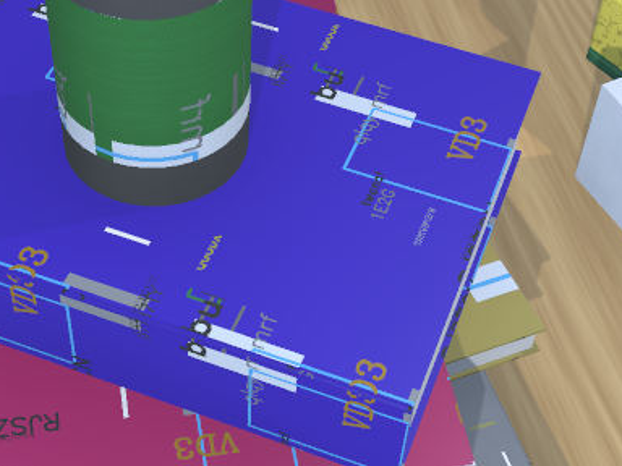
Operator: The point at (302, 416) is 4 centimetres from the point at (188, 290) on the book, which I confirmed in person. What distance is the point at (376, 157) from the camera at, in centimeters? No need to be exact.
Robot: 34
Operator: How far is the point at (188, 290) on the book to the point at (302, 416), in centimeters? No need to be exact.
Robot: 4
